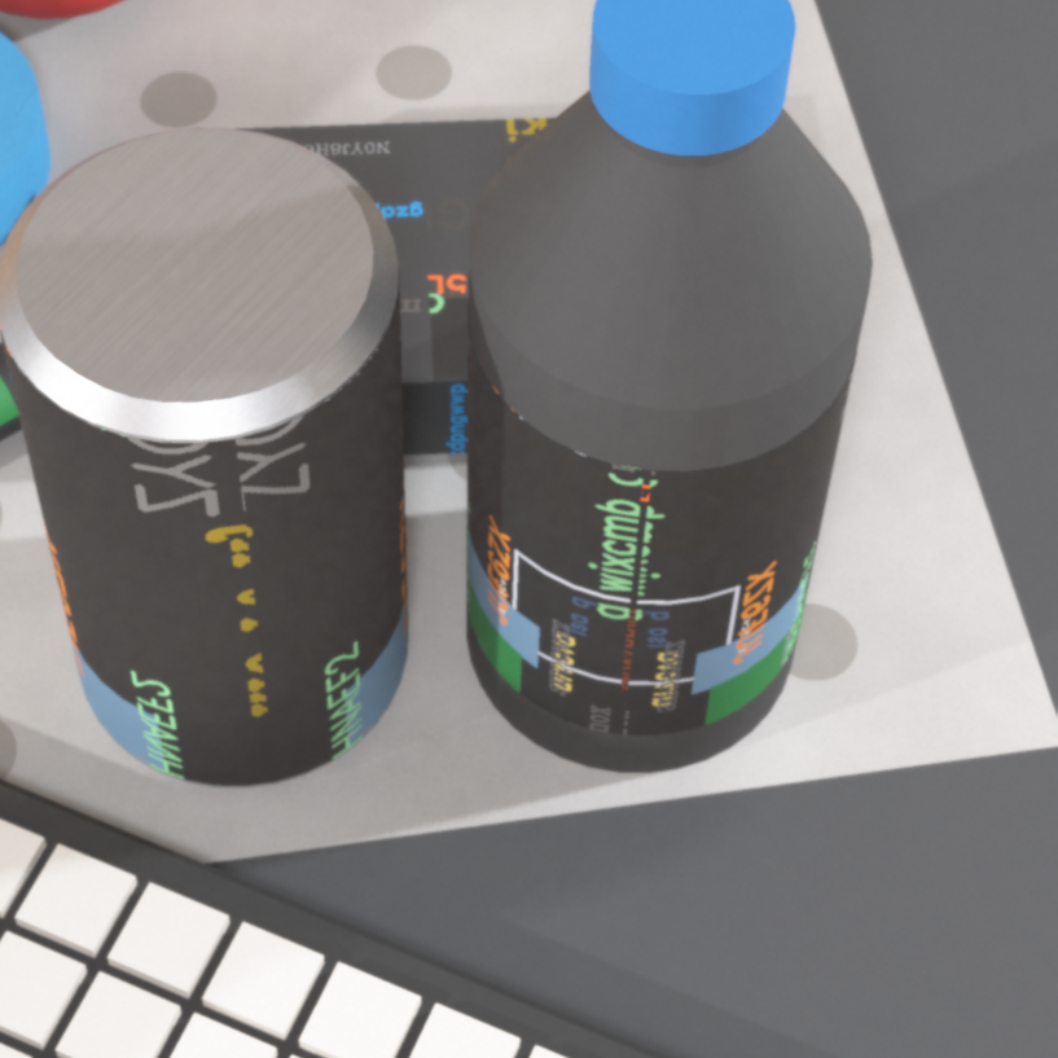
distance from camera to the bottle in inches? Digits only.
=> 15.7
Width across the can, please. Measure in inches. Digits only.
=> 2.5
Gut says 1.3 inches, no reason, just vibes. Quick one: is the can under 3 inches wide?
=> yes
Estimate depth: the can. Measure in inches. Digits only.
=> 15.7
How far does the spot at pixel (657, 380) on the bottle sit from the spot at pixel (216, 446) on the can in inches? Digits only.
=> 2.7
